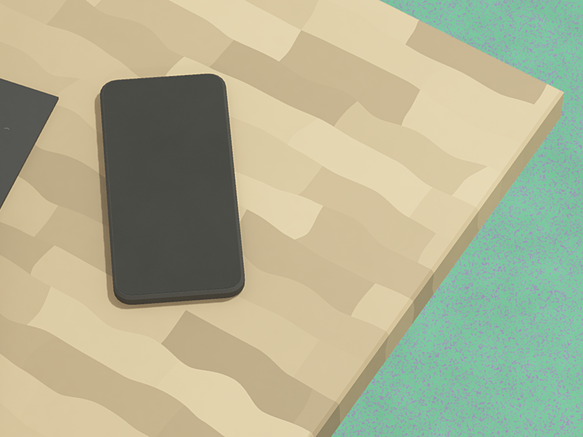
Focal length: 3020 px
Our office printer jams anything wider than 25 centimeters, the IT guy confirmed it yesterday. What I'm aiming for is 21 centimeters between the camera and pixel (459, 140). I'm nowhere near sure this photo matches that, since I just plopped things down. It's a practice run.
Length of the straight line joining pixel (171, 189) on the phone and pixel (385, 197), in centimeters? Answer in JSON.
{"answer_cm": 12}
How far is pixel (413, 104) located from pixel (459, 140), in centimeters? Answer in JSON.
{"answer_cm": 4}
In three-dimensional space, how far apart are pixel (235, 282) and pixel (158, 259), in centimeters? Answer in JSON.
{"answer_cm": 4}
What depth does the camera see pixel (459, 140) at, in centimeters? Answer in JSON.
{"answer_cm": 167}
